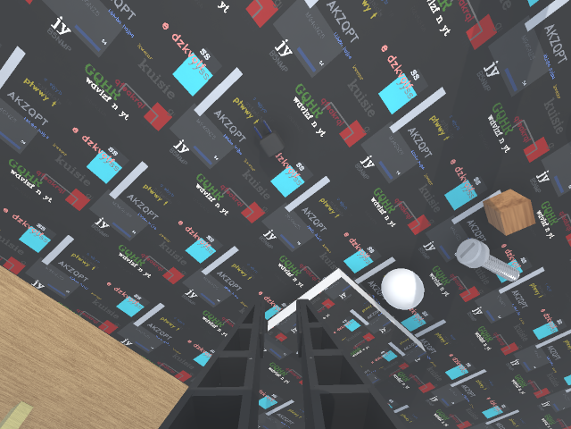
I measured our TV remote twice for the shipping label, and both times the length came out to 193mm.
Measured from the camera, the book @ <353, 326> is 467mm away.
